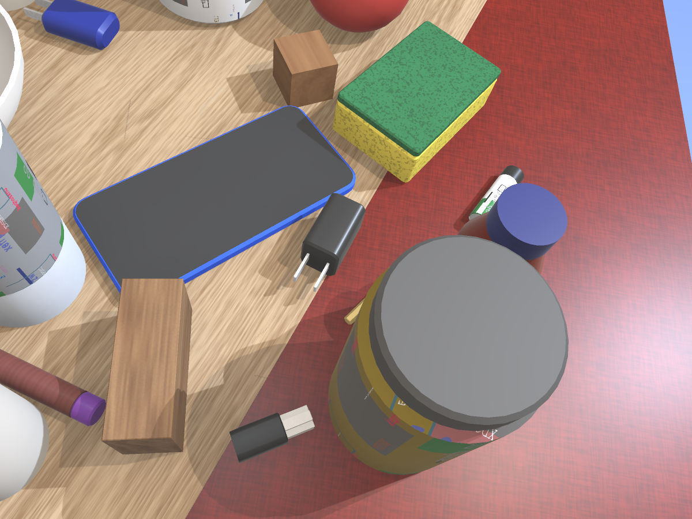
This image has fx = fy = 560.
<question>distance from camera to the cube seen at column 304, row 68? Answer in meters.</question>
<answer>0.36 meters</answer>
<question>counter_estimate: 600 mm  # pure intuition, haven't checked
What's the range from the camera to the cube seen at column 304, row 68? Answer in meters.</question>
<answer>0.36 meters</answer>
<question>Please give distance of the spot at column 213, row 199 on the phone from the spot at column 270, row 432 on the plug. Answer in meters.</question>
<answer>0.142 meters</answer>
